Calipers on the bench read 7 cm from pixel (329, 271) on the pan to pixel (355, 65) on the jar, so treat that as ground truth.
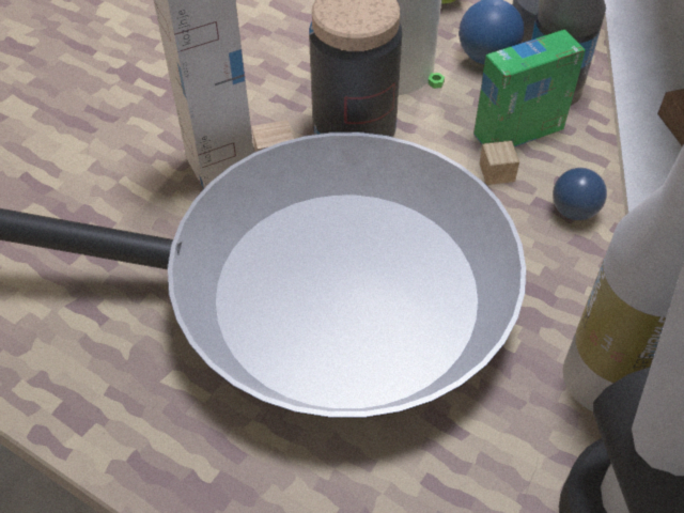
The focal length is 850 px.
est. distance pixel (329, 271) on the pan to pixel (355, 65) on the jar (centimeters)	7
